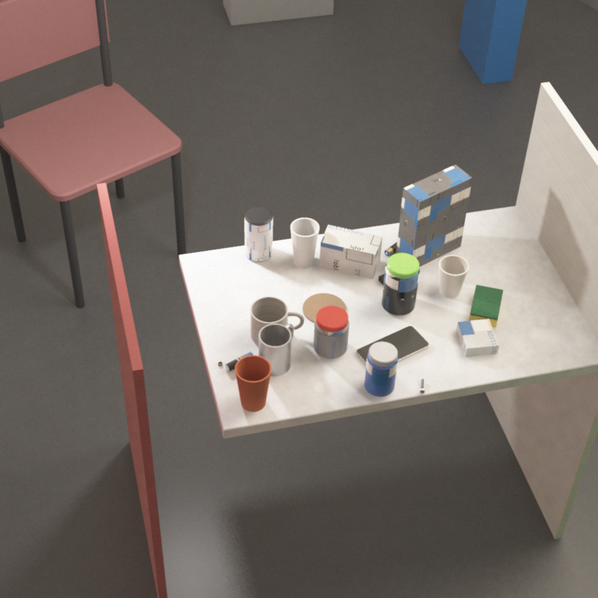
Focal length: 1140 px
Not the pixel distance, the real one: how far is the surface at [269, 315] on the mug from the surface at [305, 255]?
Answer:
About 0.19 metres.
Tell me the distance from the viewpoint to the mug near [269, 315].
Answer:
About 2.57 metres.
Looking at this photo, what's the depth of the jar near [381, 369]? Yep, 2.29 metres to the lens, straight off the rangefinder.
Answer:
2.29 metres.
